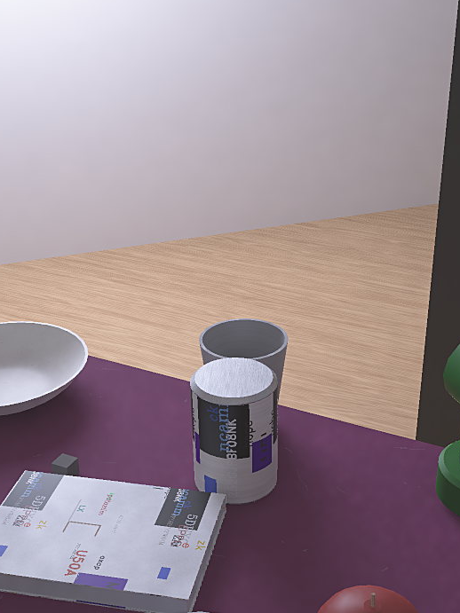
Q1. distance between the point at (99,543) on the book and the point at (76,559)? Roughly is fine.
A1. Between the point at (99,543) on the book and the point at (76,559), the distance is 0.02 metres.

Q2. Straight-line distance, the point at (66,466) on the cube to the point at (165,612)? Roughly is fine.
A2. As the crow flies, the point at (66,466) on the cube to the point at (165,612) is 0.19 metres.

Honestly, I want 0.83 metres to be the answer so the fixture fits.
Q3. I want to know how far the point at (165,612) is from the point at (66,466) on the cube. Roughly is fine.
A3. Taking depth into account, the point at (66,466) on the cube and the point at (165,612) are 0.19 metres apart.

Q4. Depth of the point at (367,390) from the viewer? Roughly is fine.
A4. The distance between the lens and the point at (367,390) is 2.63 metres.

